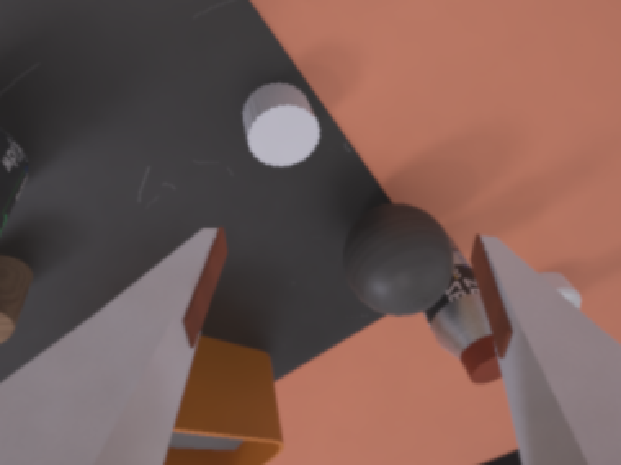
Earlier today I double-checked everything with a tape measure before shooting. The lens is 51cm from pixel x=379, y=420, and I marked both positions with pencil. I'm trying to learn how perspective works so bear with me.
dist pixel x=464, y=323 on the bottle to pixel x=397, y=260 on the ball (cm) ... 6.9
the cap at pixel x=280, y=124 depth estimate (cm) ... 19.8
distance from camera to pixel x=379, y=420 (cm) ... 51
